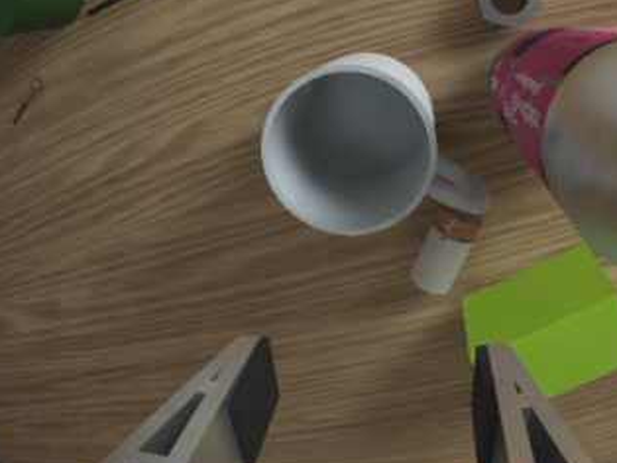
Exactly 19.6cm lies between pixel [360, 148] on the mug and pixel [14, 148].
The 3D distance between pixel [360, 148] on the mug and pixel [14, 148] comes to 19.6cm.
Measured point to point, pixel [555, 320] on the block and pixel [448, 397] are 10.2cm apart.
